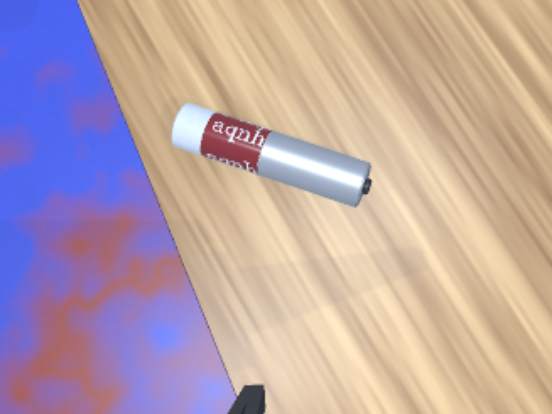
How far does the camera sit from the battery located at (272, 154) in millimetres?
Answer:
154 mm
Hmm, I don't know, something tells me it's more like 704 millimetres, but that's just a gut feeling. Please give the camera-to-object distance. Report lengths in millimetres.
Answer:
154 mm
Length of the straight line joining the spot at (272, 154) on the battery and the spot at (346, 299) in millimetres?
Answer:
36 mm
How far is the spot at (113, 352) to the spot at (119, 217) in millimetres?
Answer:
30 mm
